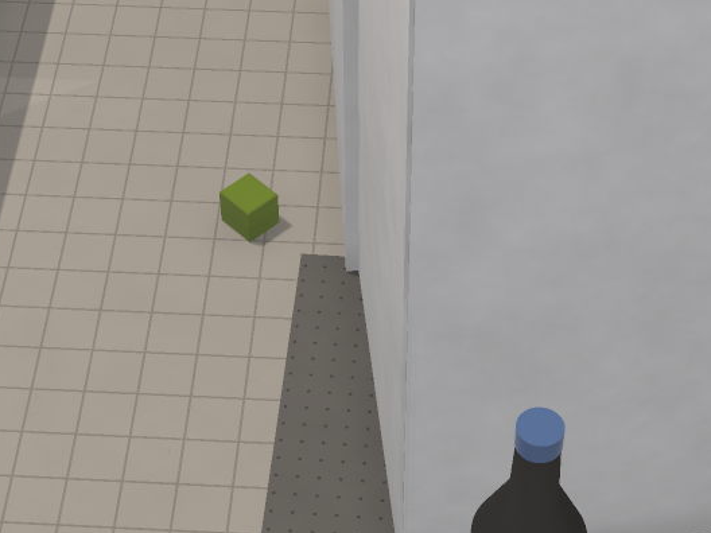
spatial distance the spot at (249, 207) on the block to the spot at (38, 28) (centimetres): 35.5
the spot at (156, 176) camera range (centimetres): 175
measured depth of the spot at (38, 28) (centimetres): 188.6
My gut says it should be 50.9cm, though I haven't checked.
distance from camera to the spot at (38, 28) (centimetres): 188.6
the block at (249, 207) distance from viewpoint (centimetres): 167.2
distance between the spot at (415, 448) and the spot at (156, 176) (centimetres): 48.8
